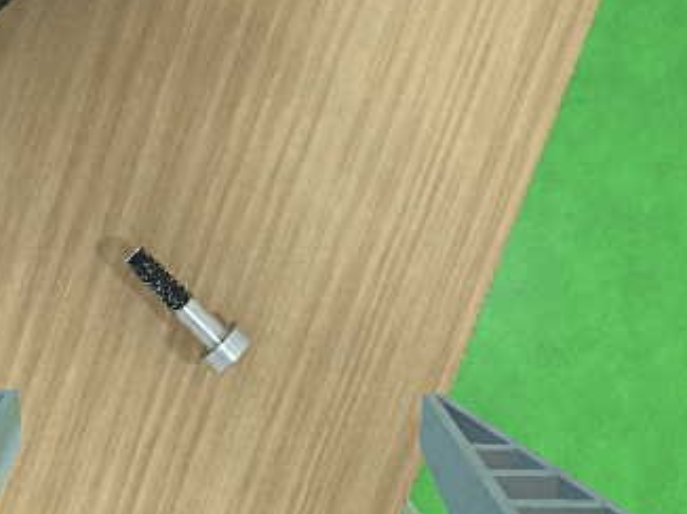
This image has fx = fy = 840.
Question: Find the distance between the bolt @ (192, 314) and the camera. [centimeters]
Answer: 44.5

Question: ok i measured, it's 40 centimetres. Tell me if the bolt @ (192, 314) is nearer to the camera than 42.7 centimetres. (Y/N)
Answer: Y

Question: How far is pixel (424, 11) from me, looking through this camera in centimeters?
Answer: 43.6

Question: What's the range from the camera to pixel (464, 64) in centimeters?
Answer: 44.3

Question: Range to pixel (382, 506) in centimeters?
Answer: 45.3

